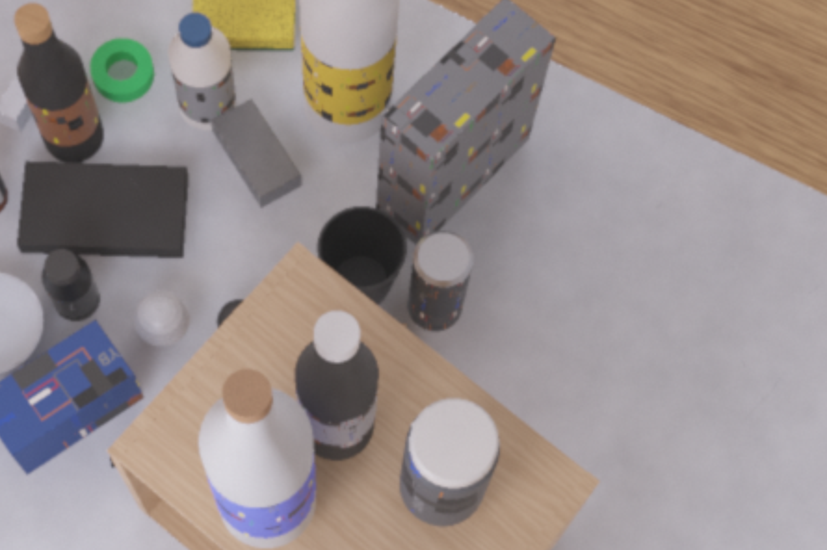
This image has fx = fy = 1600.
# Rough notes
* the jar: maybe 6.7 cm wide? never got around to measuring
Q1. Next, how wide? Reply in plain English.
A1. Measured across, the jar comes to 6.4 cm.

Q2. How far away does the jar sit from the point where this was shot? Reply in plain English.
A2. The distance from the camera to the jar is 111.2 cm.

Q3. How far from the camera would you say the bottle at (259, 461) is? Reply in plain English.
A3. Seen from the camera, the bottle at (259, 461) lies at a depth of 102.9 cm.

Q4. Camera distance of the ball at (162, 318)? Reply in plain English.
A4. The ball at (162, 318) sits 147 cm from the camera.

